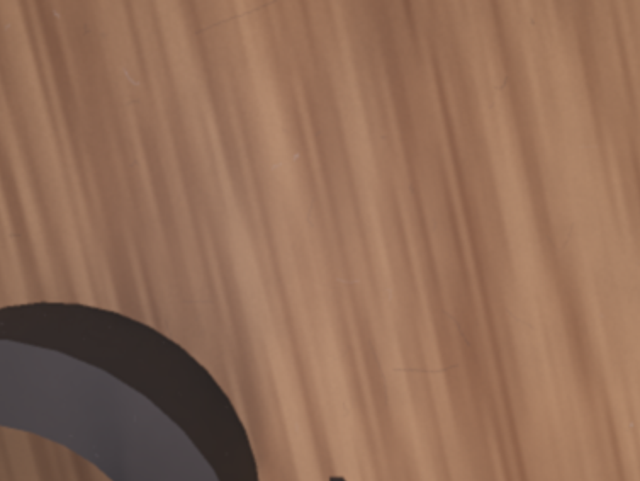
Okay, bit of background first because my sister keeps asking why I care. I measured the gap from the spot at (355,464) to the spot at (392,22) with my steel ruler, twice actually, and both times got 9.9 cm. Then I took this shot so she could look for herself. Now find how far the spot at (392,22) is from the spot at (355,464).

9.9 cm

